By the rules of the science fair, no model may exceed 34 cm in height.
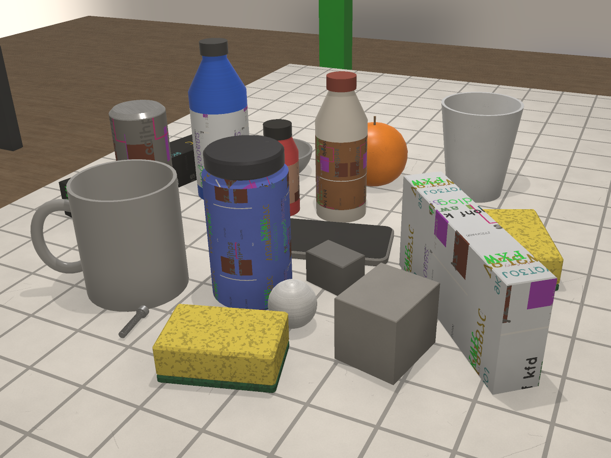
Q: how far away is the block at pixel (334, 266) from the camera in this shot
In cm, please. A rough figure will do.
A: 59
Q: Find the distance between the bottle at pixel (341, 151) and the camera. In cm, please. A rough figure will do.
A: 69
